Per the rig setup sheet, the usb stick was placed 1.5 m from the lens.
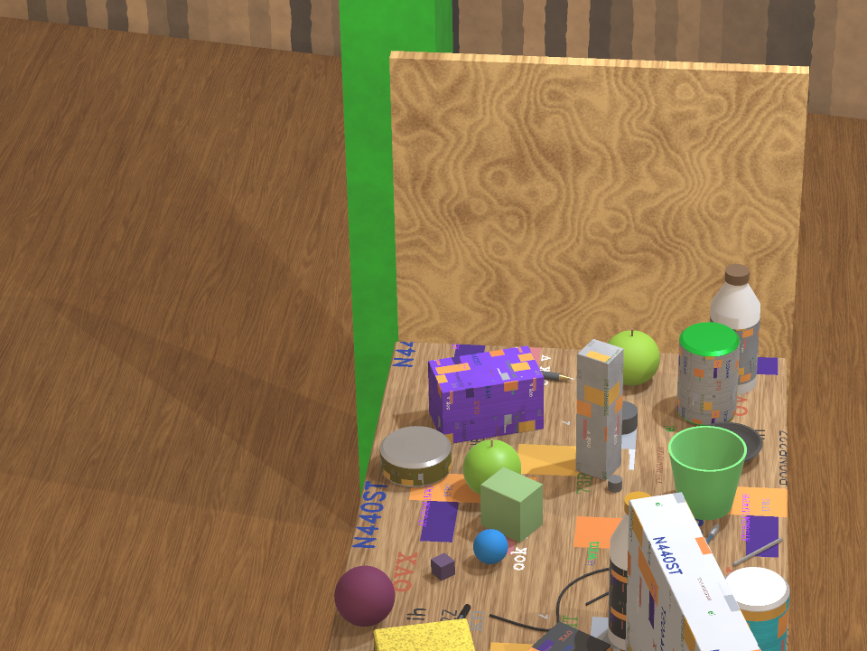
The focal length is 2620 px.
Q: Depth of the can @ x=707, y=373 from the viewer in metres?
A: 3.2 m
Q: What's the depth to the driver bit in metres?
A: 3 m
